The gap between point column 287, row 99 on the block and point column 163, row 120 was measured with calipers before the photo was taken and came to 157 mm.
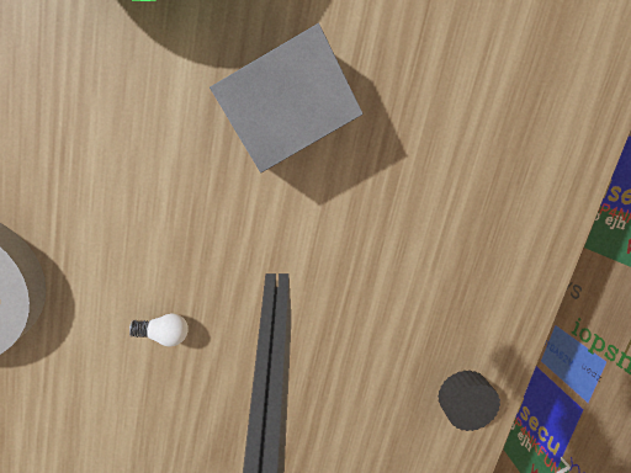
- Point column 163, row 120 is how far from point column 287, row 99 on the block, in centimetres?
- That's given as 15.7 cm.
